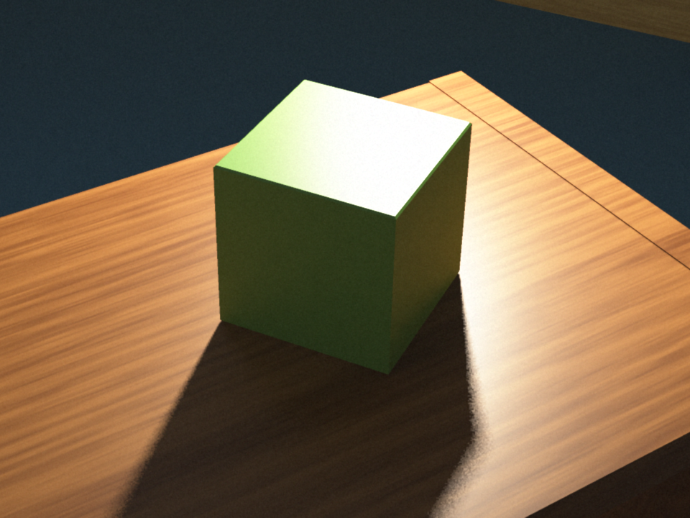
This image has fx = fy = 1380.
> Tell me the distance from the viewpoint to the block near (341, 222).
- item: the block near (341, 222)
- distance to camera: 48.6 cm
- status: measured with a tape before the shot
48.6 cm.
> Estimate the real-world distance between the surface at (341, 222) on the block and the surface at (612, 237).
15.7 cm.
